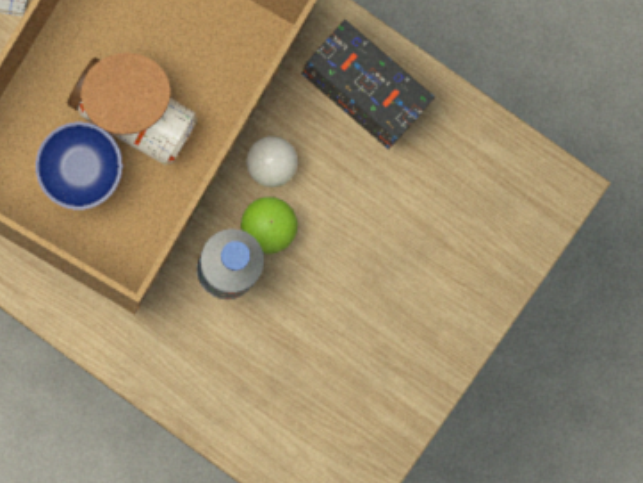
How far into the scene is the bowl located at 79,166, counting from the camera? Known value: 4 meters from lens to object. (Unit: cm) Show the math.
Distance from the camera: about 400.0 cm (given)
Answer: 400.0 cm
